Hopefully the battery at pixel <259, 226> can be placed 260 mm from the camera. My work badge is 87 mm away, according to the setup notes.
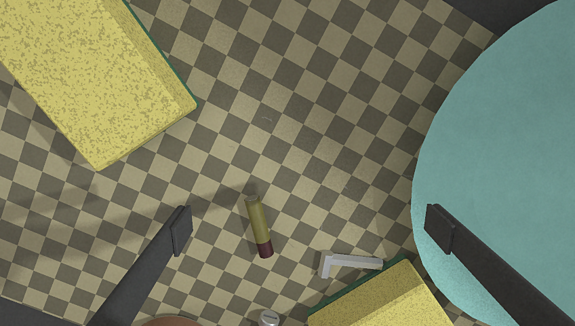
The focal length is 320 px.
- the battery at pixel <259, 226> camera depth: 210 mm
